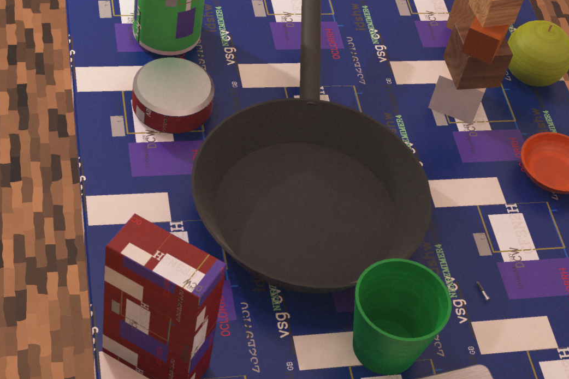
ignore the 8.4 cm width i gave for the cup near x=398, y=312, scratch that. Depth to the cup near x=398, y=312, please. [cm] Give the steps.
Real span ≈ 8.4 cm
Opposite edges: (354, 314), (447, 319)
Span in pixels = √((447 - 354)² + (319 - 314)²) = 93 px
Focal length ≈ 1140 px
Distance from the camera = focal length × real span / span in pixels = 1140 × 8.4 / 93 = 103.0 cm
